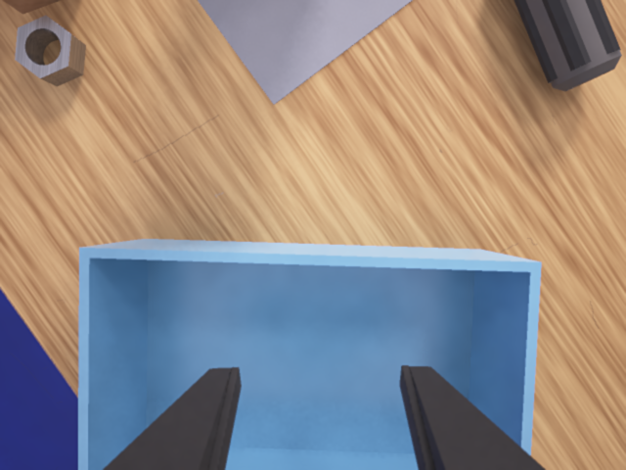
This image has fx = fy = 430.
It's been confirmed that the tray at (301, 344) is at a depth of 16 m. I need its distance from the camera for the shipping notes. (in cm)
That 16 m doesn't fit this picture. I'd estimate 16.5 cm.
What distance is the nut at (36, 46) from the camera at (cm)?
about 16 cm
